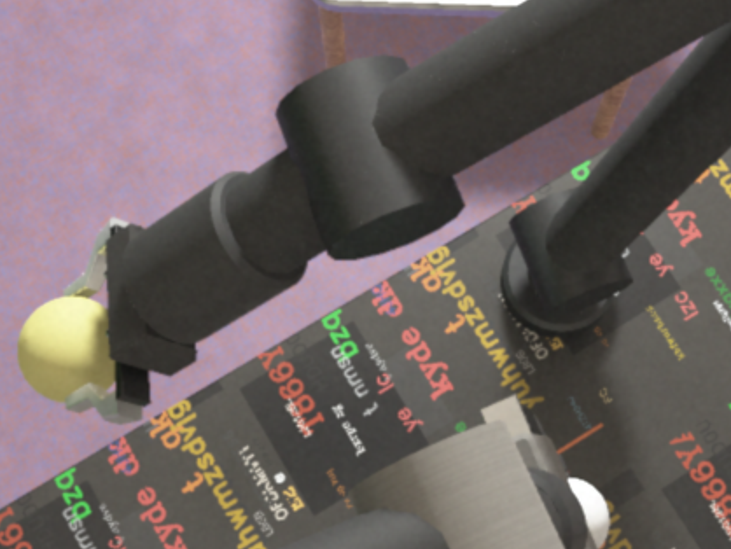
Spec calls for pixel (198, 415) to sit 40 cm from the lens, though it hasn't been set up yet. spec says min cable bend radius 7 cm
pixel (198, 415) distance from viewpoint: 108 cm
